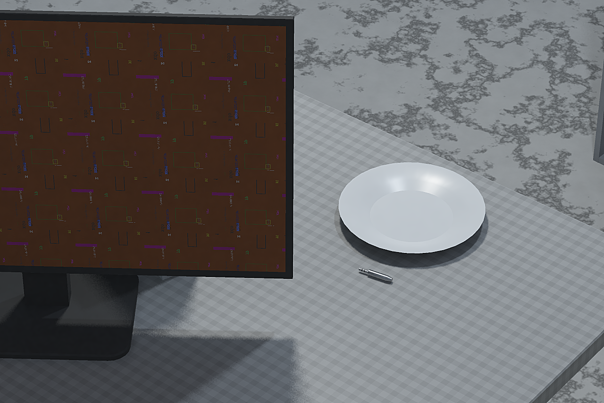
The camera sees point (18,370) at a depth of 8.9 ft.
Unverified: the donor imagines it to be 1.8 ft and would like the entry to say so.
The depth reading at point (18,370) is 8.9 ft.
